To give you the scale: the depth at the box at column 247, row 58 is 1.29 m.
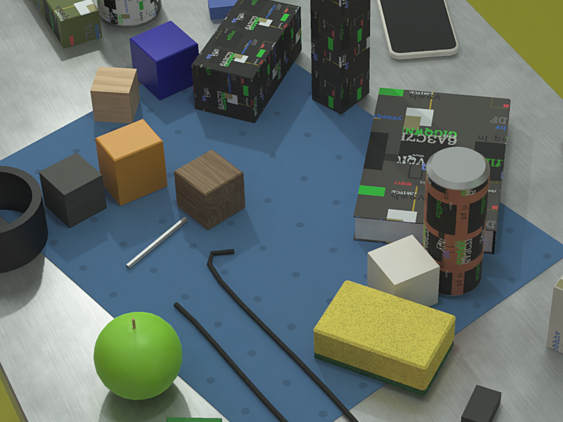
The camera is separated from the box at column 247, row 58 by 1.29 m.
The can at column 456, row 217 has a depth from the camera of 1.1 m.
